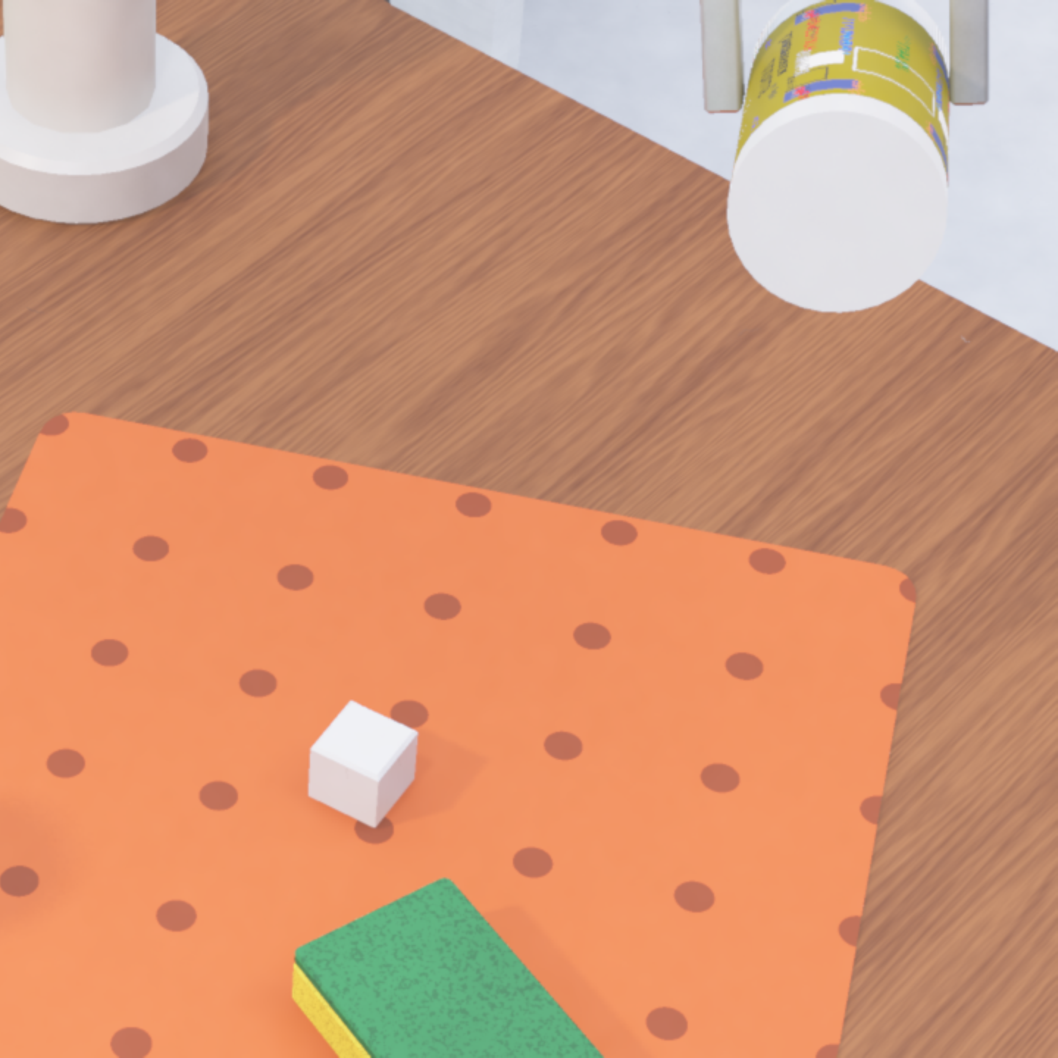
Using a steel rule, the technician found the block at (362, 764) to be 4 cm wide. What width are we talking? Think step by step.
Actual size ~ 4.0 cm (given)
Answer: 4.0 cm
